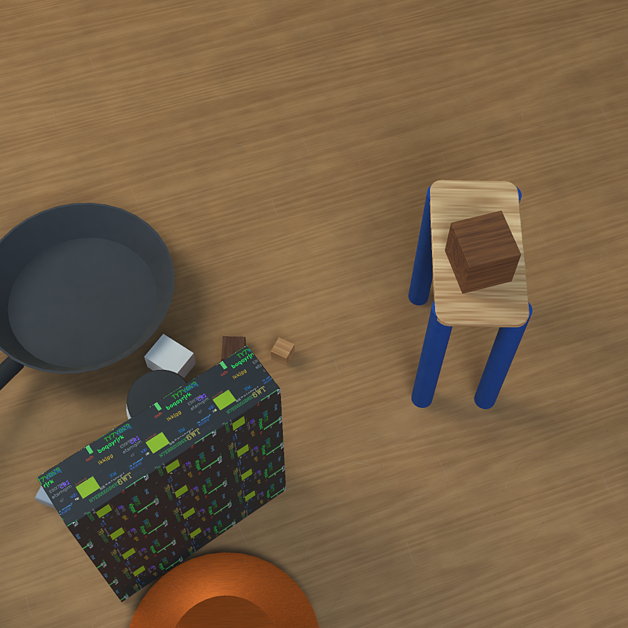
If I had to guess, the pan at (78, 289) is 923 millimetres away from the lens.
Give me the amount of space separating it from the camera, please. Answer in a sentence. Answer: The pan at (78, 289) sits 1292 millimetres from the camera.
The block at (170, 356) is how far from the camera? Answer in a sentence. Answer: The distance between the lens and the block at (170, 356) is 1221 millimetres.
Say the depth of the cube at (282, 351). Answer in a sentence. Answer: The distance from the camera to the cube at (282, 351) is 1234 millimetres.
